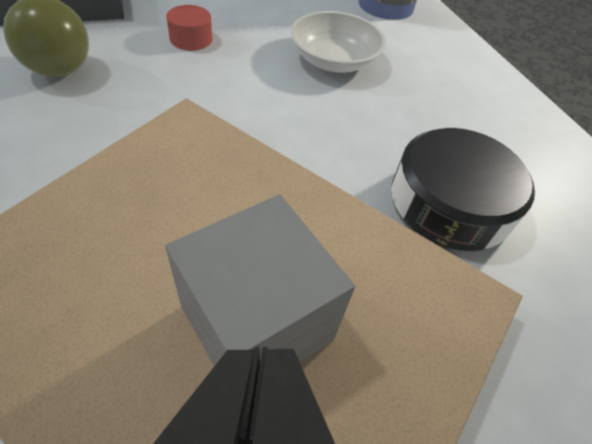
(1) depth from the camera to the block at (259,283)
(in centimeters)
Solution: About 16.3 centimeters.
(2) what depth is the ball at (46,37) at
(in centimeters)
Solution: About 30.8 centimeters.
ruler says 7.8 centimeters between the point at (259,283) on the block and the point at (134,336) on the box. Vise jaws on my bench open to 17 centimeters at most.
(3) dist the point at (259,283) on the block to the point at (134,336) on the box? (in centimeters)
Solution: 7.8 centimeters.
